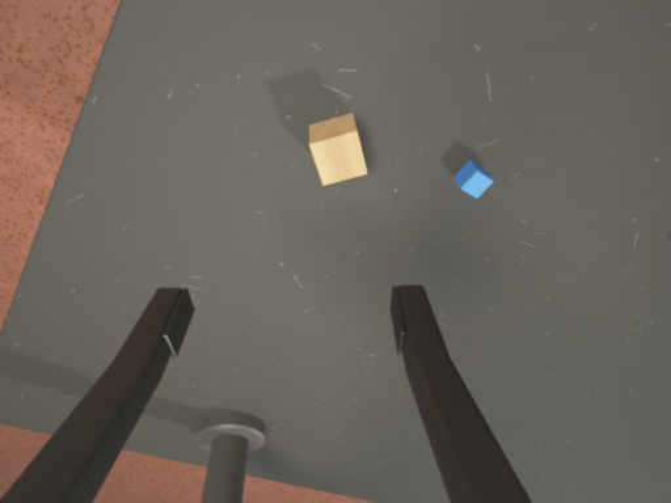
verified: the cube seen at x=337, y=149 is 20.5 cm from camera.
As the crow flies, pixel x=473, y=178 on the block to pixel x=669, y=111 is 12.4 cm.
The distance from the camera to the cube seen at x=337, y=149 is 20.5 cm.
